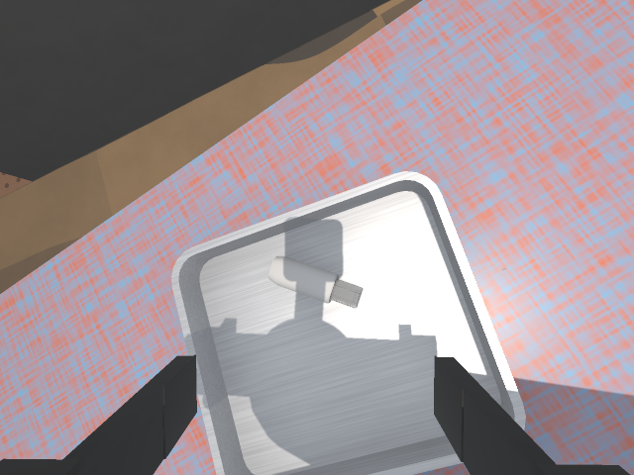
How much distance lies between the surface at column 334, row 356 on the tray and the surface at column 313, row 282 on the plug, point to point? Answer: approximately 1.7 inches
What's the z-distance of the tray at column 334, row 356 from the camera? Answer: approximately 8.5 inches
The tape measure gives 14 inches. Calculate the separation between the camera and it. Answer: 14 inches
